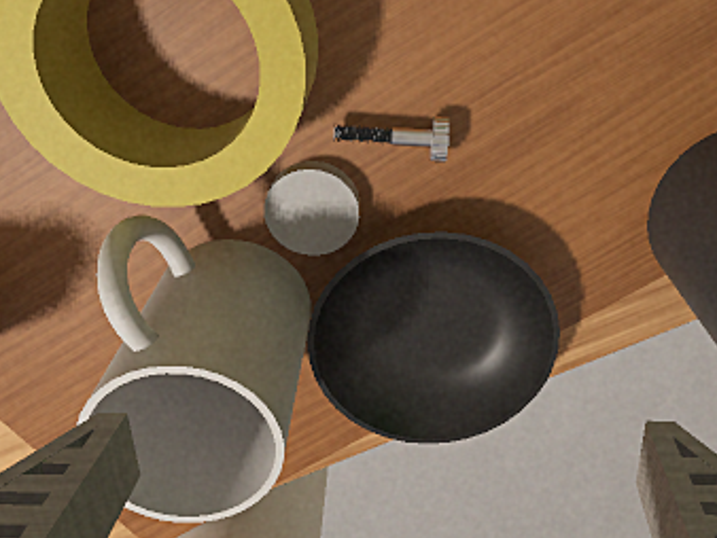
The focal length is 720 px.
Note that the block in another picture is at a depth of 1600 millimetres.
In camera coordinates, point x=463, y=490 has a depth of 1432 millimetres.
